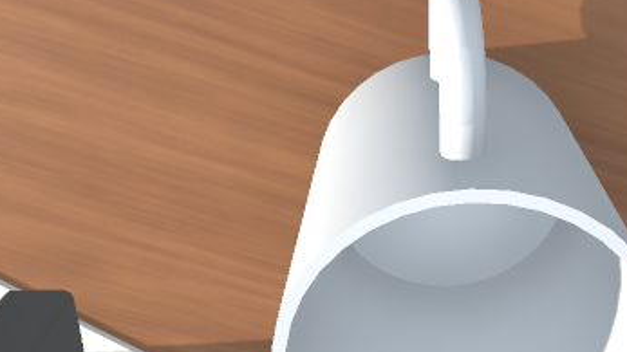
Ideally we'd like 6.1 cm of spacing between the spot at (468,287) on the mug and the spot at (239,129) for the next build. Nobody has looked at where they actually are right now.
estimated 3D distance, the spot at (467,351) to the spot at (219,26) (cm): 12.8
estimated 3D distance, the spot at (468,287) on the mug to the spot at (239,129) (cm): 9.7
